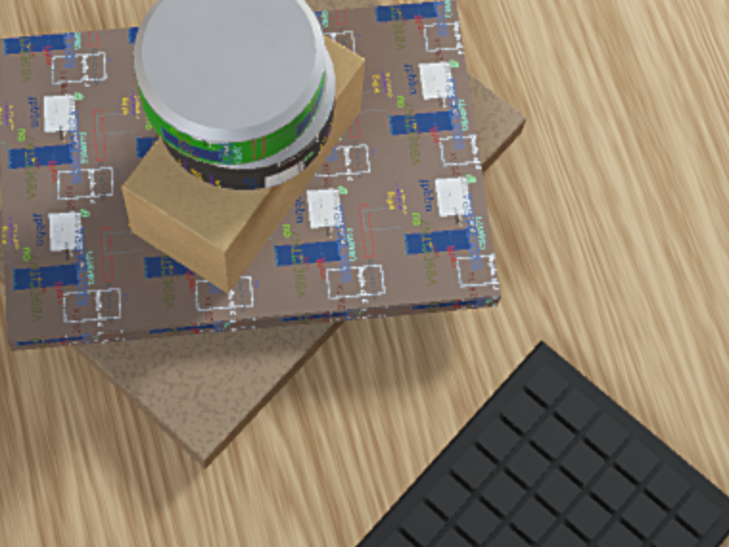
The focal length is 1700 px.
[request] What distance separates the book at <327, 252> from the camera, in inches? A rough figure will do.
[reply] Around 34 in.
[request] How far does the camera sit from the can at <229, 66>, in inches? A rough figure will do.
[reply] 29 in.
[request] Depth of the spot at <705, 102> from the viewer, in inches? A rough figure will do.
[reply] Estimated at 37 in.
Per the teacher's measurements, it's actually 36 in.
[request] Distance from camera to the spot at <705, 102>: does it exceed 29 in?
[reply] yes
